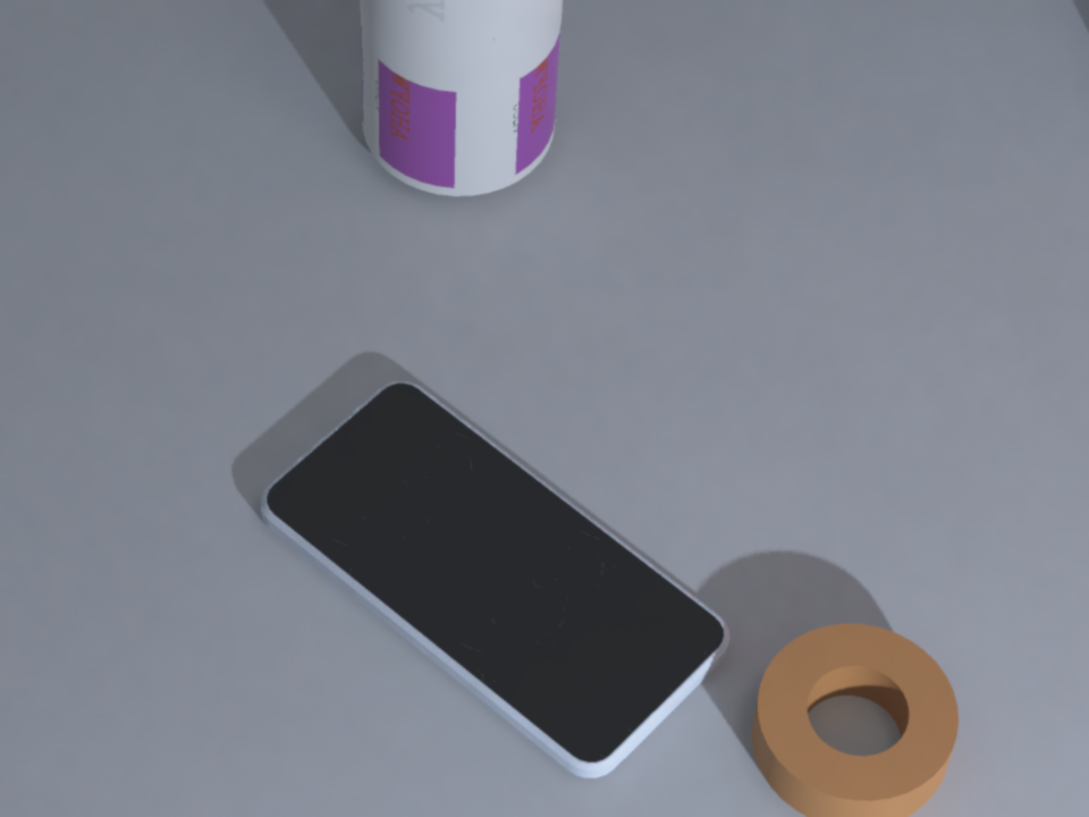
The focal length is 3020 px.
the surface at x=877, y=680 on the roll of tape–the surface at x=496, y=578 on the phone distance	5 inches
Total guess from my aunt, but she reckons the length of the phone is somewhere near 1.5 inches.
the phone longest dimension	6 inches
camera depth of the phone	38.5 inches
